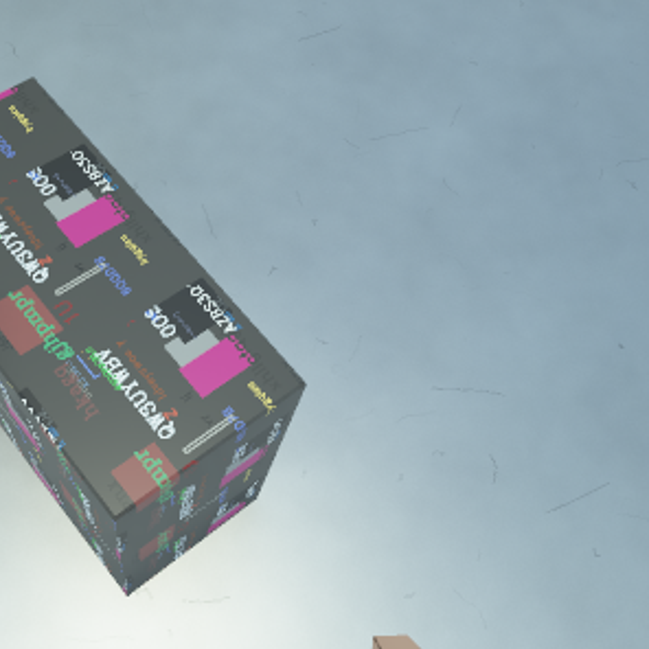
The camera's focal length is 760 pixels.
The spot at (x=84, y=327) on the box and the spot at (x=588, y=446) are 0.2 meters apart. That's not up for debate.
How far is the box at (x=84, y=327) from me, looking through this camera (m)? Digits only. 0.174
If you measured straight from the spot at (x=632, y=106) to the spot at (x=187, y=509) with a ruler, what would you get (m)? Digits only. 0.3
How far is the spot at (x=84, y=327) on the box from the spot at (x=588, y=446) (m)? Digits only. 0.2
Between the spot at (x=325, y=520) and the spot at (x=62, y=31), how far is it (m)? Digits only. 0.245
